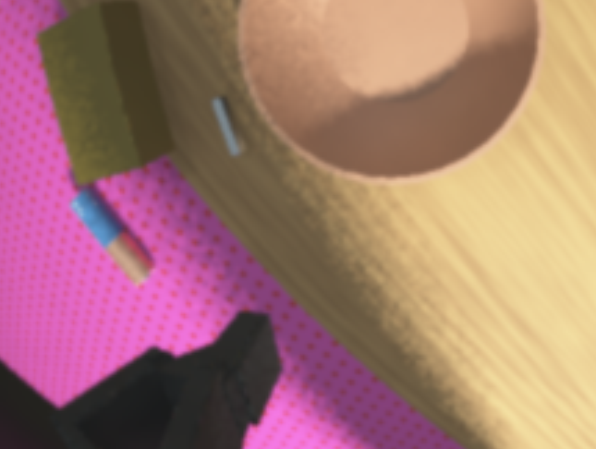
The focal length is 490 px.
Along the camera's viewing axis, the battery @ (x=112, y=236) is 0.294 m out.
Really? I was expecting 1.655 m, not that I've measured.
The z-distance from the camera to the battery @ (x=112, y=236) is 0.294 m.
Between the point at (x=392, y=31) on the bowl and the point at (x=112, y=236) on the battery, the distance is 0.204 m.
